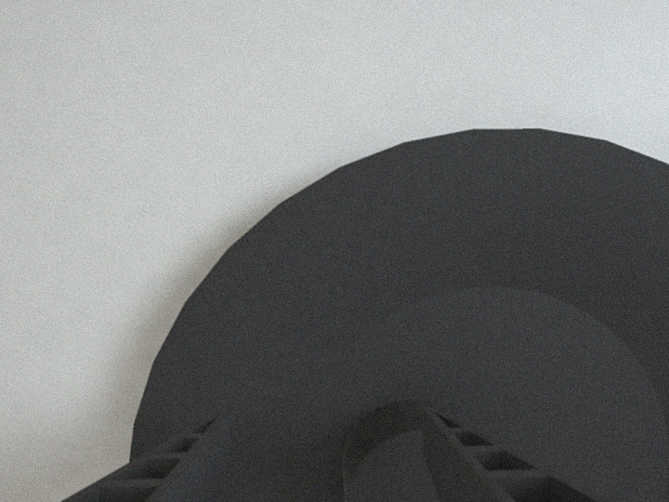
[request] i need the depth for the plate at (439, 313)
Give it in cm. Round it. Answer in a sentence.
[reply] The camera sees the plate at (439, 313) at a depth of 14 cm.
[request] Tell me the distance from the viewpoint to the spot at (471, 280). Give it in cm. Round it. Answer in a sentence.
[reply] Relative to the camera, the spot at (471, 280) sits at a depth of 14 cm.
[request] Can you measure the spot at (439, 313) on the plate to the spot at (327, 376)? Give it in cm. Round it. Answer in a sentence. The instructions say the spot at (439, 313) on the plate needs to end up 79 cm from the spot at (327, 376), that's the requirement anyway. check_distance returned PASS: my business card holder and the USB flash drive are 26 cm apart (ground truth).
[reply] The straight-line distance between the spot at (439, 313) on the plate and the spot at (327, 376) is 5 cm.
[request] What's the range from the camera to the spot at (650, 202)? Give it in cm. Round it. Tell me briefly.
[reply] The camera depth at the spot at (650, 202) is 13 cm.
